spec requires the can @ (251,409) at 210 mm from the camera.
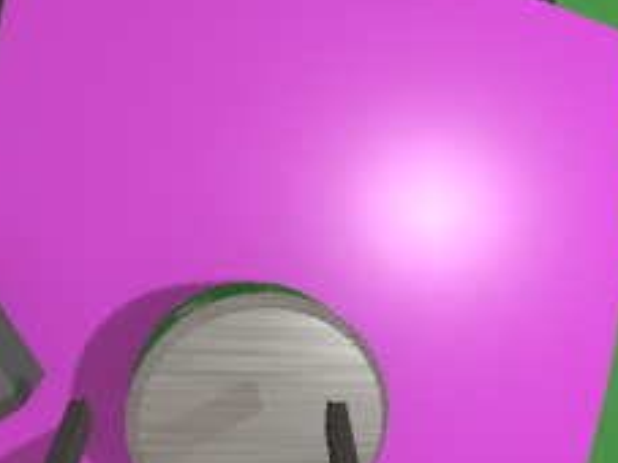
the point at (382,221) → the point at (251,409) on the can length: 84 mm
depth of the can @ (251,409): 172 mm
